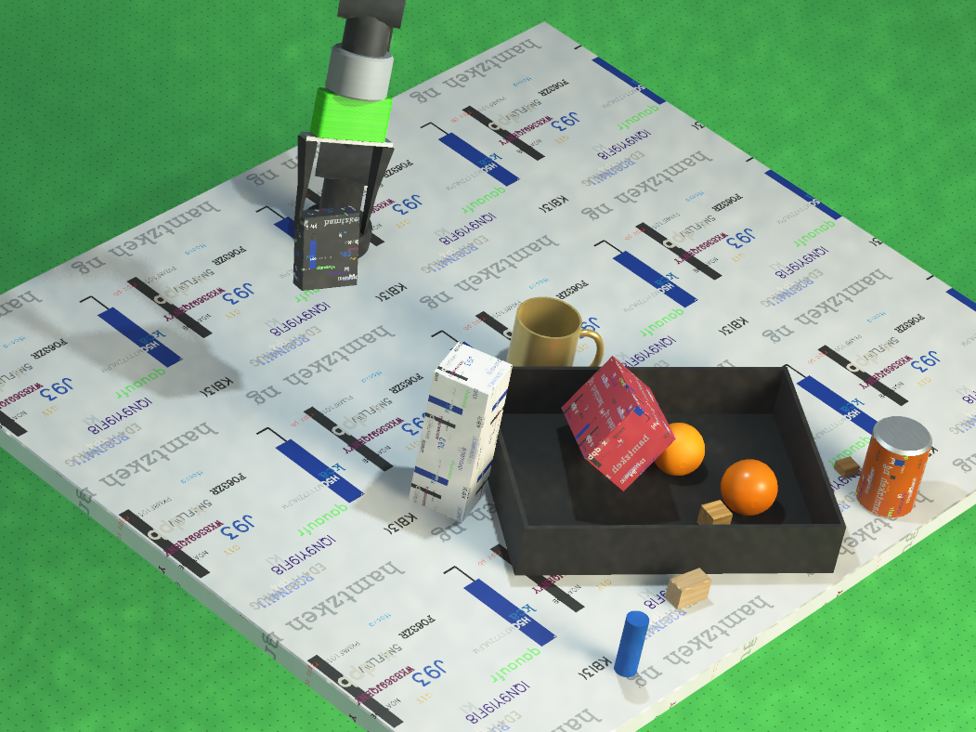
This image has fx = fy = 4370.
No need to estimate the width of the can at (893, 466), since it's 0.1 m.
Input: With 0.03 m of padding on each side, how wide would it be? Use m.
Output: 0.16 m
